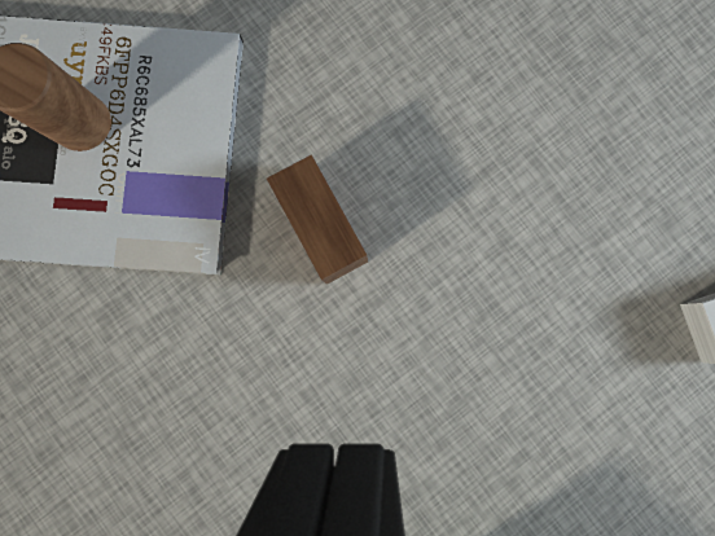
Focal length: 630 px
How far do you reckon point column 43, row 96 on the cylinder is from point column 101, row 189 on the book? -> 7cm
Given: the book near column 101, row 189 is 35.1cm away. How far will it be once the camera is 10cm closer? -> 25.1cm
